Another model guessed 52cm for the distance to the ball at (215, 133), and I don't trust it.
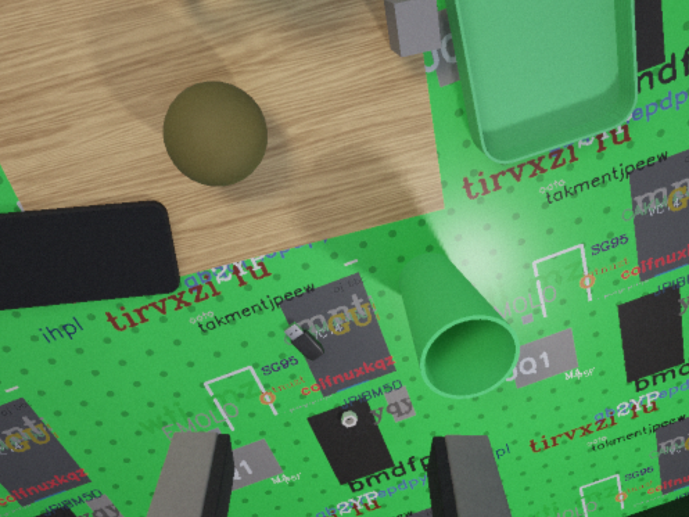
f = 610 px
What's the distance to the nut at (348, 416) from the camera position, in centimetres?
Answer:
Approximately 56.1cm.
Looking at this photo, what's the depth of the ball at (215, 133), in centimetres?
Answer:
Approximately 36.7cm.
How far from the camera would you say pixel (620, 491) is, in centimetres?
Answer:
Roughly 67.6cm.
